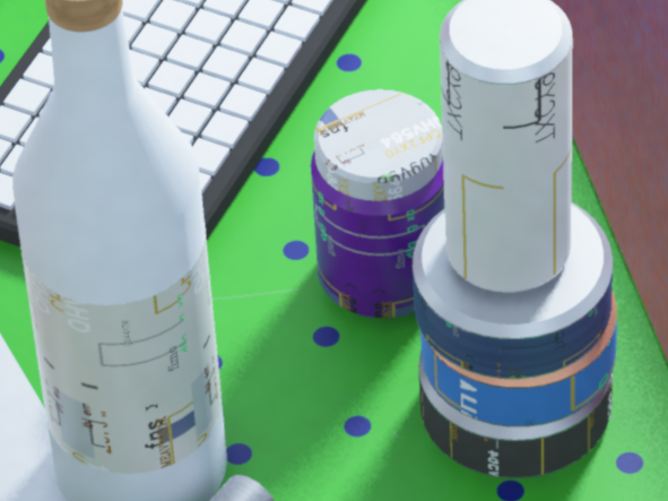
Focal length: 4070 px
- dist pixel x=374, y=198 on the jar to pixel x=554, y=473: 0.14 meters
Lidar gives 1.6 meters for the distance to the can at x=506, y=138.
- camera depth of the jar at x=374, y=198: 1.74 meters
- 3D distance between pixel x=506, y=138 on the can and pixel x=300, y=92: 0.3 meters
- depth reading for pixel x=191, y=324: 1.65 meters
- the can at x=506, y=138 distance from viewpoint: 1.6 meters
